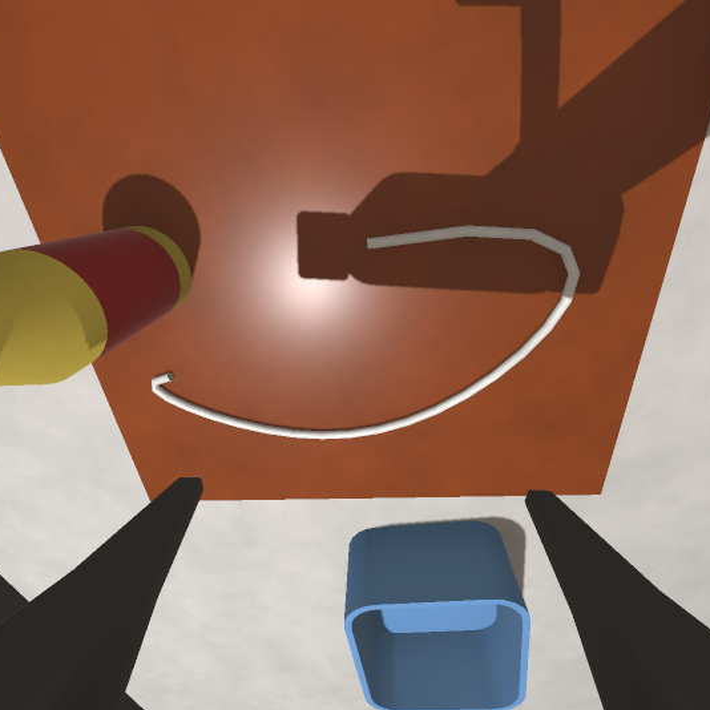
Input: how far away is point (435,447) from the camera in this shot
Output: 292 mm.
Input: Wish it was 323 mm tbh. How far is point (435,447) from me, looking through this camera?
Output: 292 mm.
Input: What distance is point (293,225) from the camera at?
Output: 222 mm.
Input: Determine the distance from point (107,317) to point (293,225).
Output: 113 mm.
